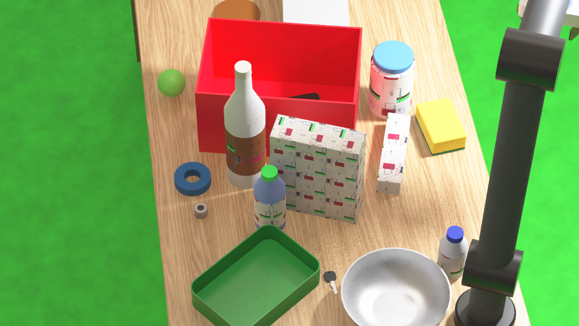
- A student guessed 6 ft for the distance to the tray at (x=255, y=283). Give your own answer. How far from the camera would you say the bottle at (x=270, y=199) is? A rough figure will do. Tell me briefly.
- 9 ft from the camera.
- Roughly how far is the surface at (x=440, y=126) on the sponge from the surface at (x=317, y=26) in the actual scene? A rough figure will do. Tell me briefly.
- 1 ft
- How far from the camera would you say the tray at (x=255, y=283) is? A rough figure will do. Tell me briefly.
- Looks like 9 ft.
